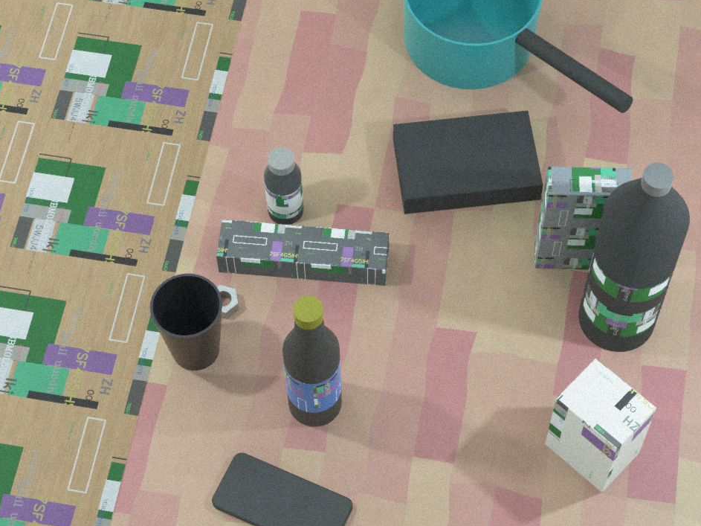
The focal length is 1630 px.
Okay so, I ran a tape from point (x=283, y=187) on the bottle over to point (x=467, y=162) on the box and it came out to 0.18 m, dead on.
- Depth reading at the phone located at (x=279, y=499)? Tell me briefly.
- The depth of the phone located at (x=279, y=499) is 1.39 m.
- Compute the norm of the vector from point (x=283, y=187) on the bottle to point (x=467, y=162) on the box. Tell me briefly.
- From point (x=283, y=187) on the bottle to point (x=467, y=162) on the box it is 0.18 m.
